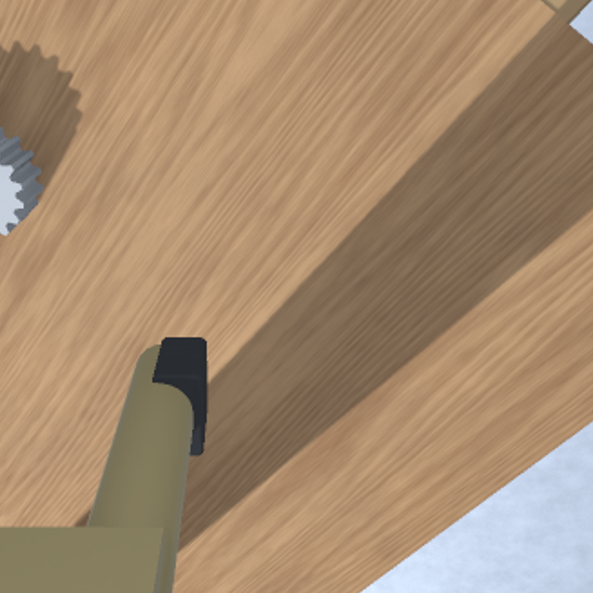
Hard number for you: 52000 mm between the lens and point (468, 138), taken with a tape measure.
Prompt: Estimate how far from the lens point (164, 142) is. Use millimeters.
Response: approx. 269 mm

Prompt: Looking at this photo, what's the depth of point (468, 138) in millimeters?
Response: Roughly 264 mm. The 52000 mm figure must have the wrong number or unit.

